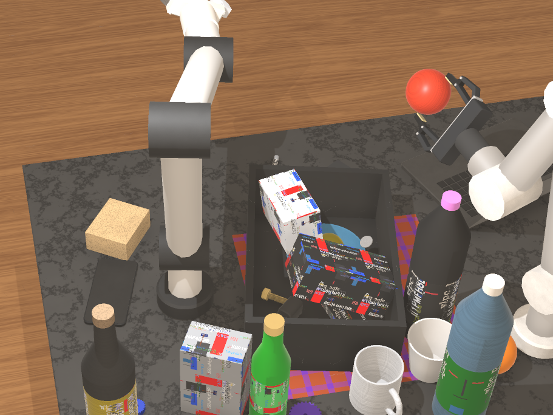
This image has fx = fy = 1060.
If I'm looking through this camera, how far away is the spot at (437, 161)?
2.16 m
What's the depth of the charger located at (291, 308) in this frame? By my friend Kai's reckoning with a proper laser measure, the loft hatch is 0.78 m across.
1.82 m
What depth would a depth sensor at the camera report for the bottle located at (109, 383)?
1.51 m
